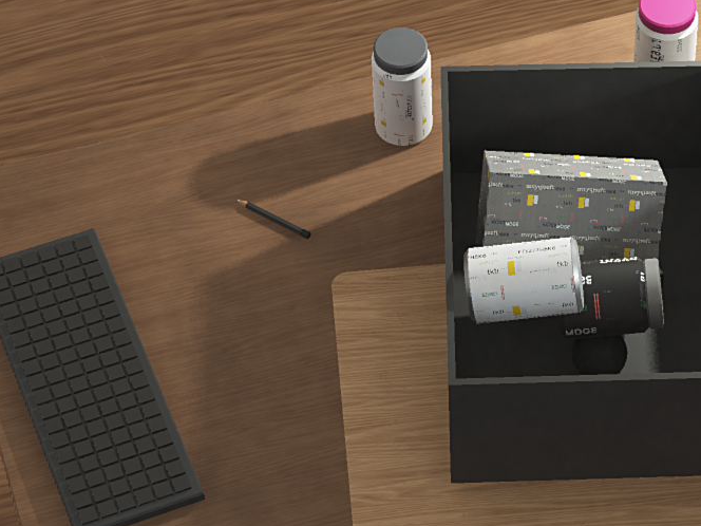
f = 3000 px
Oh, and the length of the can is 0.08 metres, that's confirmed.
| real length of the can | 0.08 metres |
